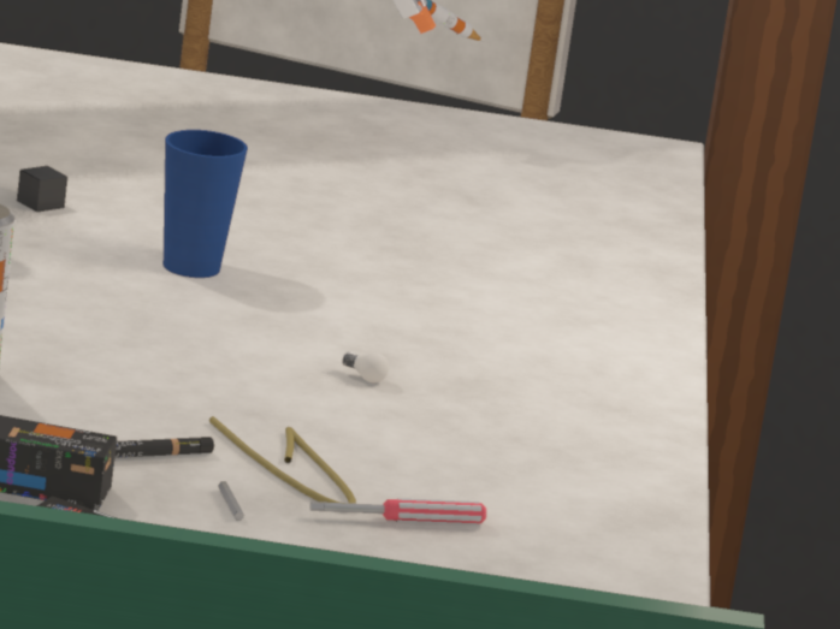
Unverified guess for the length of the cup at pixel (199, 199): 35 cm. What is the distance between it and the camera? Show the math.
Actual span ≈ 12.3 cm
Endpoints: (202, 277), (206, 131)
Span in pixels = sqrt((206 - 202)^2 + (277 - 131)^2) = 146 px
Focal length ≈ 4130 px
Depth = focal length * actual span / span in pixels = 4130 * 12.3 / 146 = 347.9 cm
